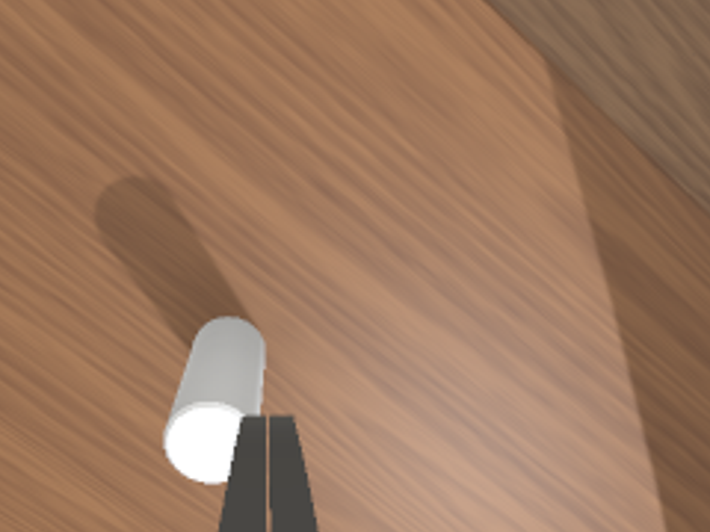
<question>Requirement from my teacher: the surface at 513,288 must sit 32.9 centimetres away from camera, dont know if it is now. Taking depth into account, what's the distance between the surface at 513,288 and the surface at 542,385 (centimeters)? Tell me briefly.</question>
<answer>Just about 4.7 centimetres.</answer>
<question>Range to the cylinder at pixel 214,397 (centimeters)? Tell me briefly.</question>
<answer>21.6 centimetres from the camera.</answer>
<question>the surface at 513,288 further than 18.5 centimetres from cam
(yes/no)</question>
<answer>Yes</answer>
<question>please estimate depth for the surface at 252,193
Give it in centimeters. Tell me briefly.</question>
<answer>26.9 centimetres or so.</answer>
